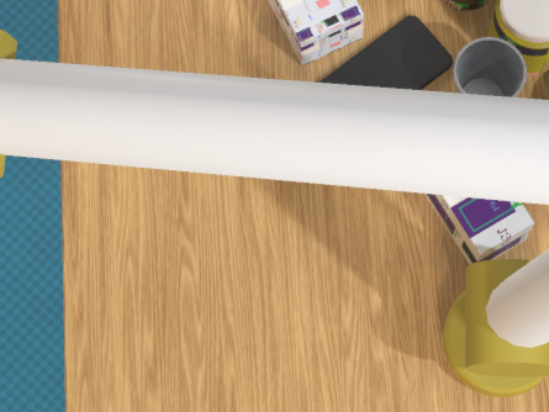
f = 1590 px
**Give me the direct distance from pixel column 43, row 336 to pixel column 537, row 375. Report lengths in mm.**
Straight-line distance, pixel column 43, row 336 to pixel column 537, row 375: 920 mm.

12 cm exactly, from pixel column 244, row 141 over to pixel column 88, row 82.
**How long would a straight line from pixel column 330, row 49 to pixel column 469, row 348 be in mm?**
A string stretched from pixel column 330, row 49 to pixel column 469, row 348 would measure 380 mm.

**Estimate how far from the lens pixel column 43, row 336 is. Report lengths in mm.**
The scene depth at pixel column 43, row 336 is 2247 mm.

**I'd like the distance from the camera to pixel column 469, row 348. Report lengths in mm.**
Measured from the camera, pixel column 469, row 348 is 1476 mm away.

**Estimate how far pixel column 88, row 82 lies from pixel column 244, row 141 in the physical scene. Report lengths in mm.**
From pixel column 244, row 141 to pixel column 88, row 82 it is 120 mm.

